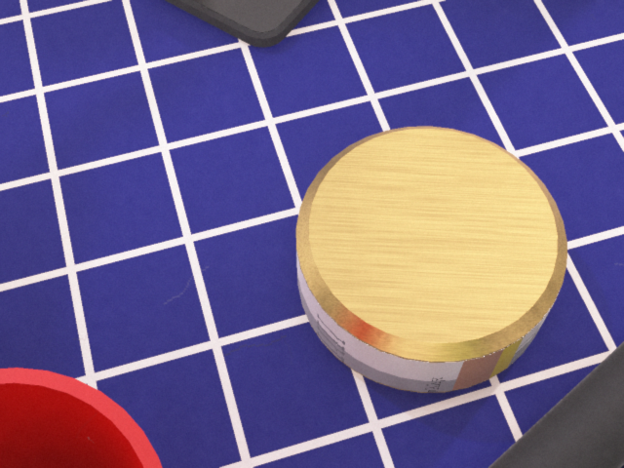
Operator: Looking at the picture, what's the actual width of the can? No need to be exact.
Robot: 8 centimeters
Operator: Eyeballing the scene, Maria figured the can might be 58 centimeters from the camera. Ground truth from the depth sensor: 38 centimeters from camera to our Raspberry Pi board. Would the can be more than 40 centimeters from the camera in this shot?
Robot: no
